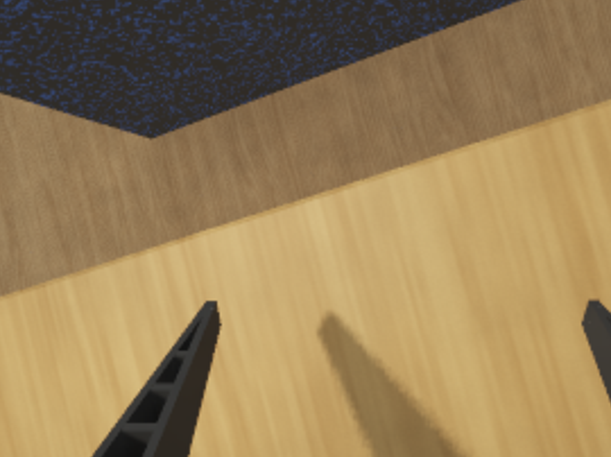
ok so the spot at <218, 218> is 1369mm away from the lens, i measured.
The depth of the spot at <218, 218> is 1369mm.
